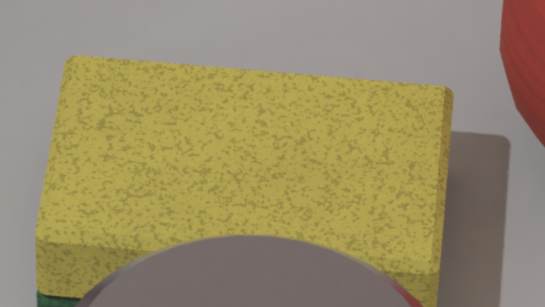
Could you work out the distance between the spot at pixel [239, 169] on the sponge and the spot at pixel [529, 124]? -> Around 7 centimeters
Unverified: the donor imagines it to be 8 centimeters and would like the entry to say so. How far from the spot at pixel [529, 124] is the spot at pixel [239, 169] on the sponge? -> Around 7 centimeters
